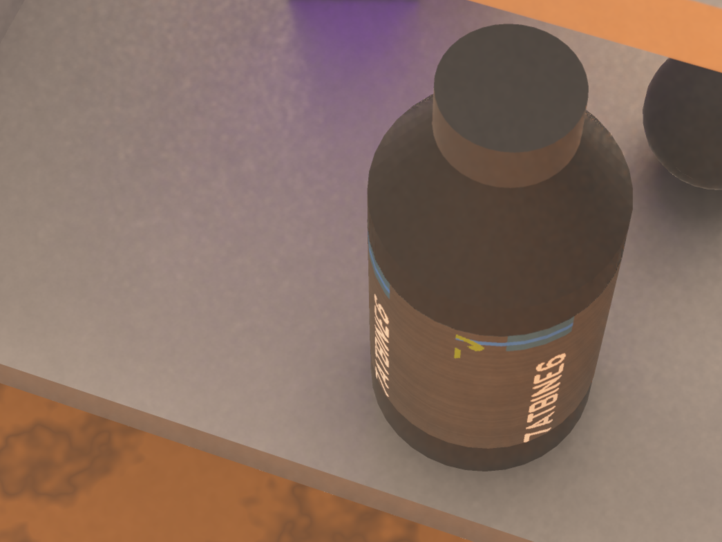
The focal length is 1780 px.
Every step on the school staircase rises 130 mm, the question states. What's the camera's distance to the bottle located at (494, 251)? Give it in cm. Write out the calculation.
Physical size ≈ 5.5 cm
Endpoints: (367, 249), (624, 245)
Apparent size = √((624 − 367)² + (249 − 245)²) = 257 px
Distance from the camera = focal length × physical size / apparent size = 1780 × 5.5 / 257 = 38.1 cm
